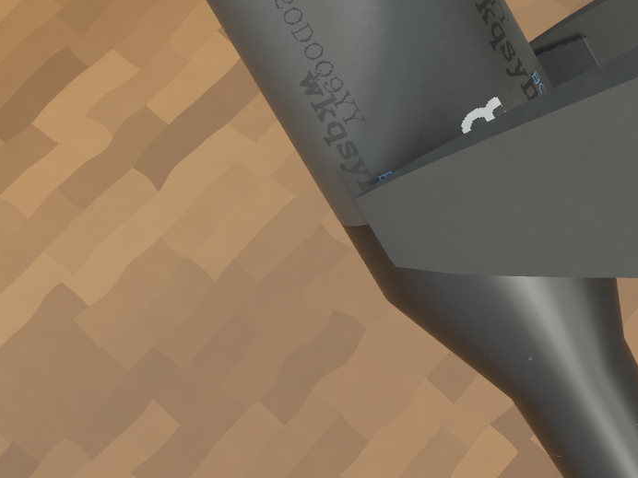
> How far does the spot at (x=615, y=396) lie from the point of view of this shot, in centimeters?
34.8
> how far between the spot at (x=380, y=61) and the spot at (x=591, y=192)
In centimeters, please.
6.6
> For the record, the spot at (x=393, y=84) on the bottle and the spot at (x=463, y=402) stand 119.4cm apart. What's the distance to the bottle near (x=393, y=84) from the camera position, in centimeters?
31.1
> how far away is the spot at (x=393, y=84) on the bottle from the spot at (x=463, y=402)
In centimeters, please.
119.4
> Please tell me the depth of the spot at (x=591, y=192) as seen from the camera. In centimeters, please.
26.4
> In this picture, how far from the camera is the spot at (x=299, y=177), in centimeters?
155.4
